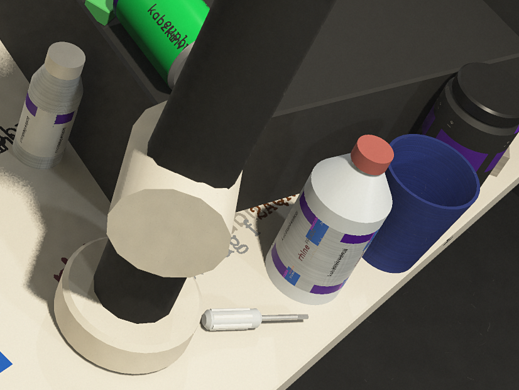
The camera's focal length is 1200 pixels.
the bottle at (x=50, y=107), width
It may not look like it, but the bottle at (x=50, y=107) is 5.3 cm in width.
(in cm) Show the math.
True span = 5.3 cm (given)
There's nothing to calculate: the width is 5.3 cm.
